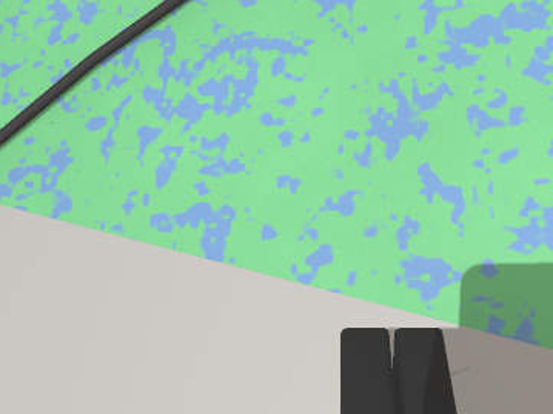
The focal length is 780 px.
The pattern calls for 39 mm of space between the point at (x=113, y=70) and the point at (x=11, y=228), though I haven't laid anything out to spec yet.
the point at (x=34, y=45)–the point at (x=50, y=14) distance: 10 mm.
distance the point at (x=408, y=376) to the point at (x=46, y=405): 105 mm.
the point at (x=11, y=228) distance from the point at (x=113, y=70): 50 mm.
